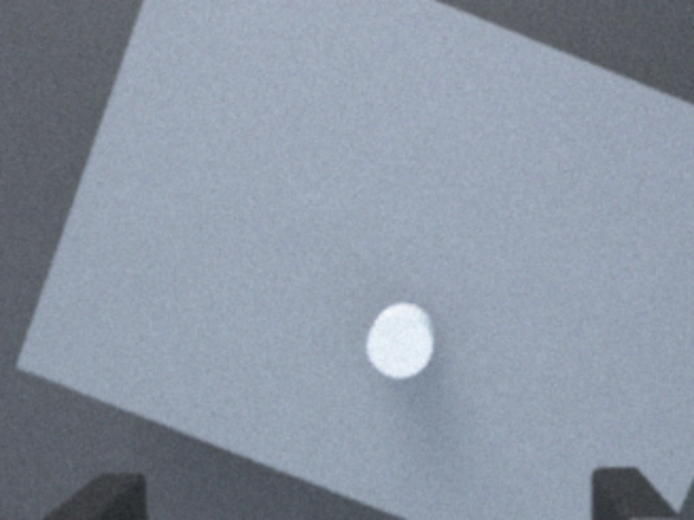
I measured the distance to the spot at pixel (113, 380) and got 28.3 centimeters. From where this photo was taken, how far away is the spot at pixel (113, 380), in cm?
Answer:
28.3 centimeters
